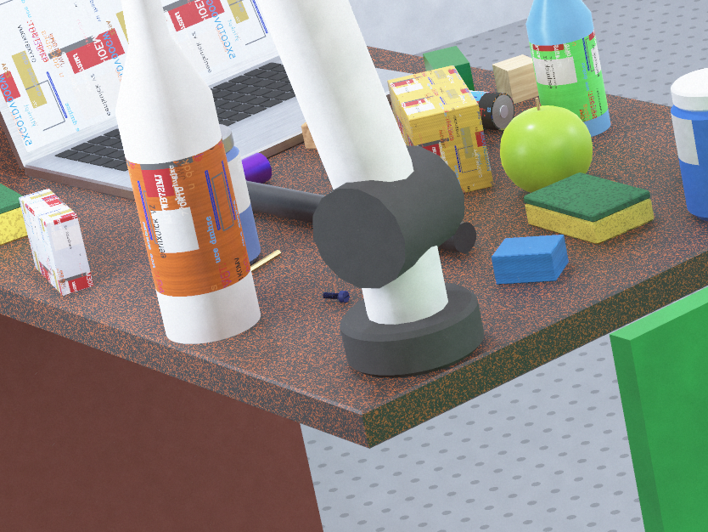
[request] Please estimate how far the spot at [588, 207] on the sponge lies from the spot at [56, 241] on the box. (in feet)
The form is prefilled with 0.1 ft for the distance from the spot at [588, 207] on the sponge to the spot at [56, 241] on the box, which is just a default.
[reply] 1.5
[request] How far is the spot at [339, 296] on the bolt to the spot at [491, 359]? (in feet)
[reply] 0.6
